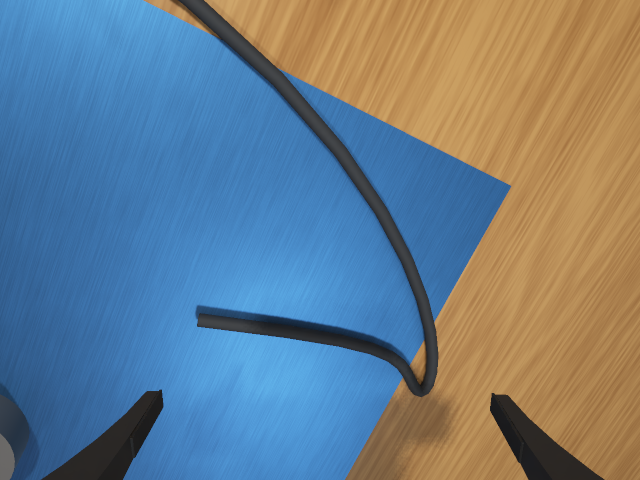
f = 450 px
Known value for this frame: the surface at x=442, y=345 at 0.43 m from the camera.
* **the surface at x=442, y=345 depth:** 0.43 m
